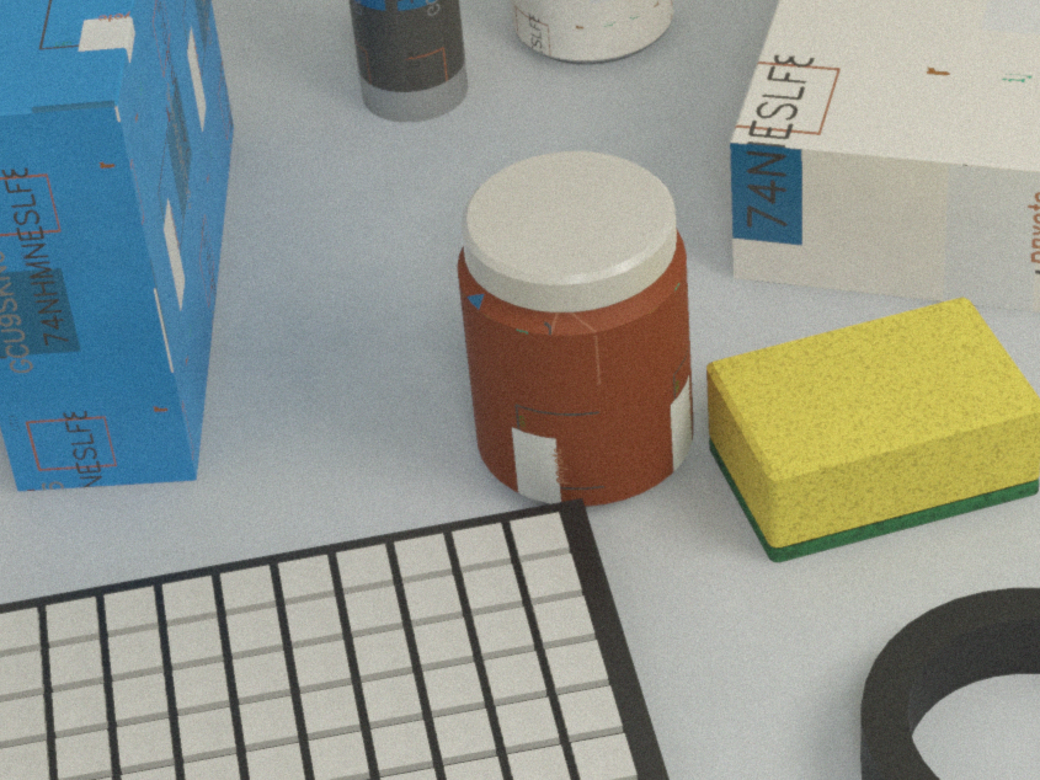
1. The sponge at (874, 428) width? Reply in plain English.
The width of the sponge at (874, 428) is 0.068 m.
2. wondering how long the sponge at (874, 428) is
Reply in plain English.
The overall length of the sponge at (874, 428) works out to 0.101 m.
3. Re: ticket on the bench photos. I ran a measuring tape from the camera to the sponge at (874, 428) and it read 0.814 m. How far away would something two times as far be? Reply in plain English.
It works out to 1.628 m.
